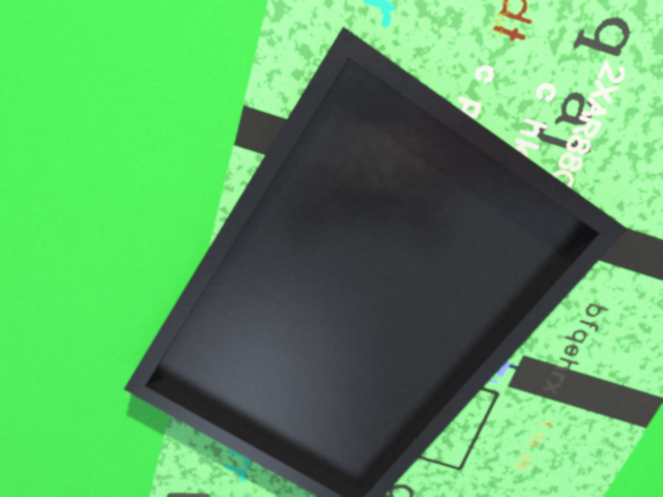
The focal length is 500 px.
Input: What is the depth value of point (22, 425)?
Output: 10 inches
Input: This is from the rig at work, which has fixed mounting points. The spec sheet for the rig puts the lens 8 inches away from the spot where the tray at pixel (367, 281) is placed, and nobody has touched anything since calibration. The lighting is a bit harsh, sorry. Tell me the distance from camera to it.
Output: 8 inches
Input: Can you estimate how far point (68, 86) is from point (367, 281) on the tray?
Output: 5 inches
